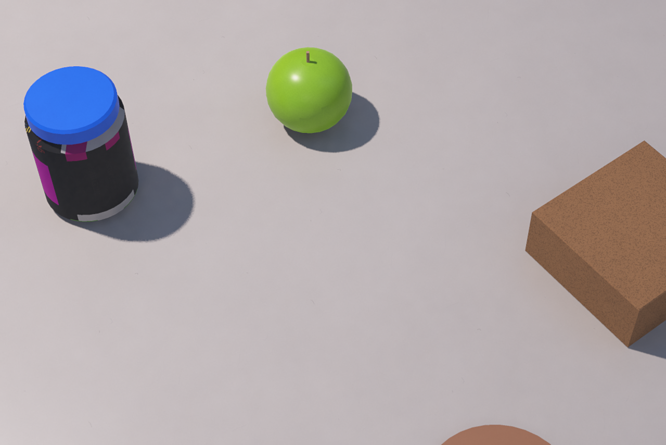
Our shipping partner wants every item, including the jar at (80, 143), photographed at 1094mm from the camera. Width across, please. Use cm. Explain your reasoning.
Depth ≈ 91.6 cm
Endpoints: (33, 157), (128, 129)
Size in the image = √((128 - 33)² + (157 - 129)²) = 99 px
Focal length ≈ 1270 px
Actual size = depth · size in the image / focal length = 91.6 · 99 / 1270 = 7.1 cm
